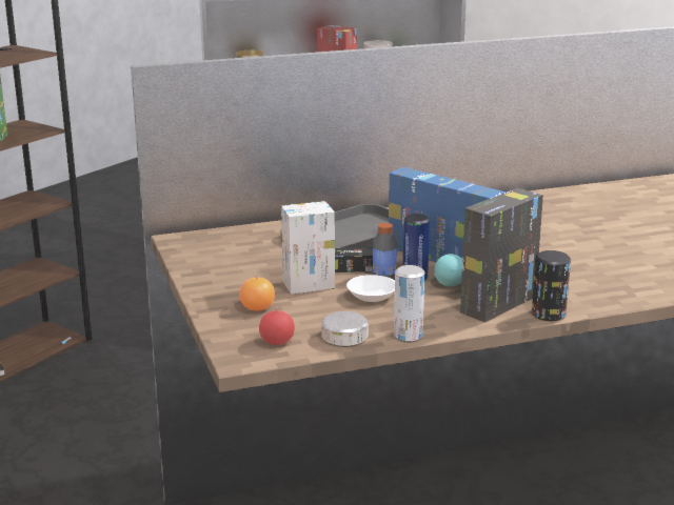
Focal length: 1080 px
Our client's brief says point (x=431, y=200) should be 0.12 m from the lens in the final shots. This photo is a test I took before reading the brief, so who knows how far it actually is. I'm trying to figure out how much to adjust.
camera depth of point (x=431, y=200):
2.27 m
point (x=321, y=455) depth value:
2.88 m
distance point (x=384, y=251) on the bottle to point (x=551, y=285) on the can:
0.36 m
